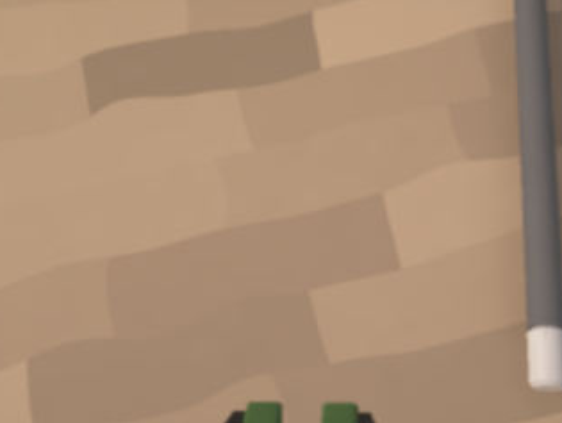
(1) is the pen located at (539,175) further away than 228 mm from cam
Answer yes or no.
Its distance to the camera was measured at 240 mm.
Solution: Yes.
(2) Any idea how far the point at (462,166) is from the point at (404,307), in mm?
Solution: ~46 mm.
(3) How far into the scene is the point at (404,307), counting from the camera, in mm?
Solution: ~240 mm.
